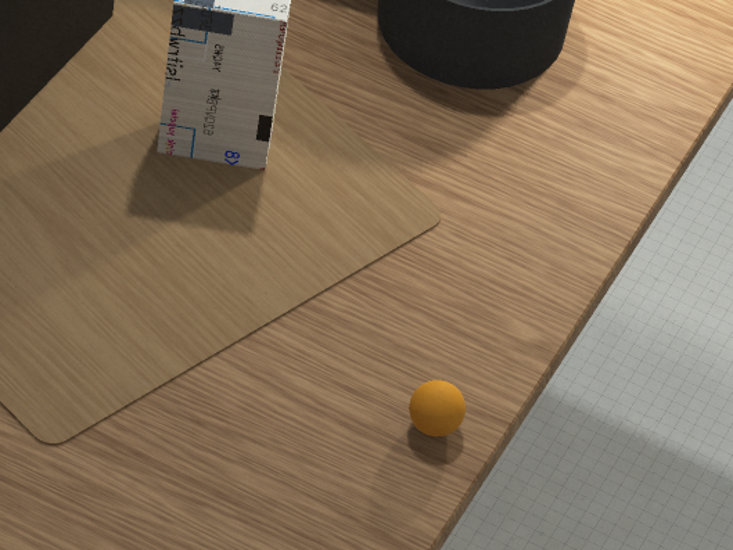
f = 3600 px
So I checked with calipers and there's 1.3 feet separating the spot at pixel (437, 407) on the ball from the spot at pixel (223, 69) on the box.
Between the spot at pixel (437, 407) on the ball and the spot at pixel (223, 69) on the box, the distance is 1.3 feet.
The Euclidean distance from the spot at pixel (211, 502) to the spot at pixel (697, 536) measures 4.5 feet.
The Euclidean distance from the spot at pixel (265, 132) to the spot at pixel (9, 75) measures 0.8 feet.
